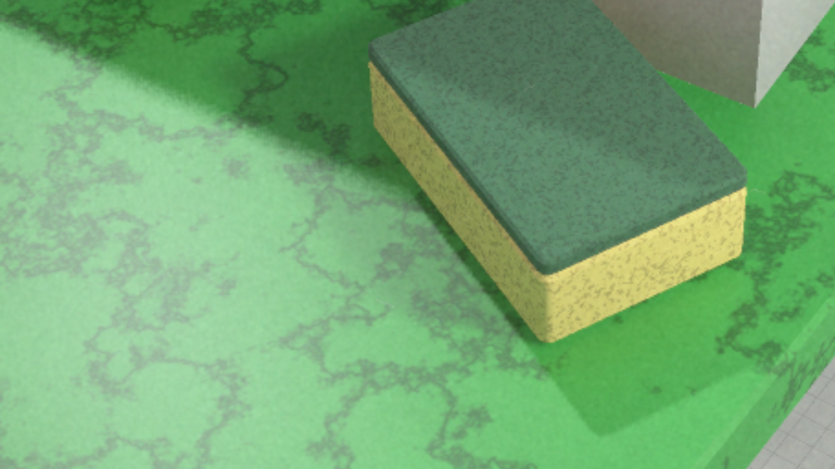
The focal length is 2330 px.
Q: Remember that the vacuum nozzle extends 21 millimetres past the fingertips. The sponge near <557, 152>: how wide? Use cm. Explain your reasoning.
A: Depth ≈ 65.4 cm
Endpoints: (452, 227), (655, 70)
Size in the image = √((655 − 452)² + (227 − 70)²) = 257 px
Physical size = depth × size in the image ÷ focal length = 65.4 × 257 ÷ 2330 = 7.2 cm
